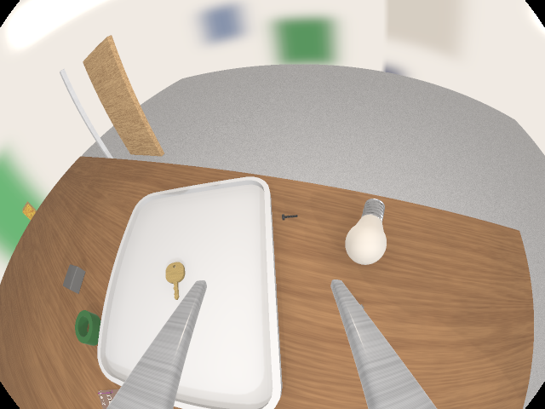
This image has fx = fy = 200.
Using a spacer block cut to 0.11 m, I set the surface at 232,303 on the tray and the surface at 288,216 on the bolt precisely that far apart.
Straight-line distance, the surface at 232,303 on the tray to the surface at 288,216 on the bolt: 0.11 m.
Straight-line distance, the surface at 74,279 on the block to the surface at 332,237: 0.367 m.
